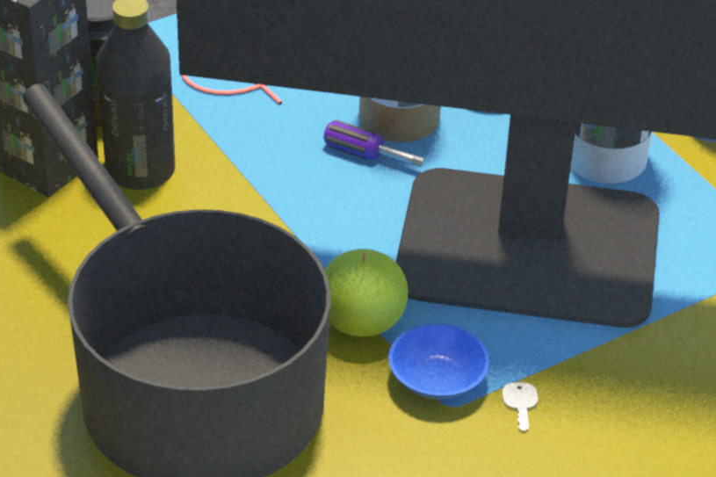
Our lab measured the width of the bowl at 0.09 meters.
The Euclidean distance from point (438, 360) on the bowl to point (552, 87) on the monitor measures 0.27 meters.
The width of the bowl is 0.09 meters.
